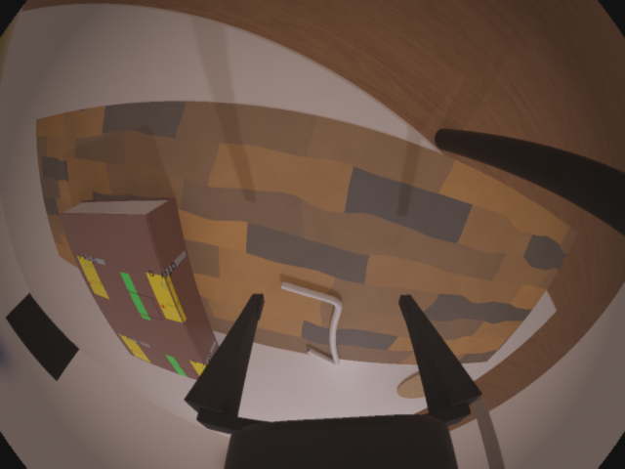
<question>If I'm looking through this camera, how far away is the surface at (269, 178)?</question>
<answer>About 135 mm.</answer>
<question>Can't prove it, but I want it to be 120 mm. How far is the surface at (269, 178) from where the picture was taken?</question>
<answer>About 135 mm.</answer>
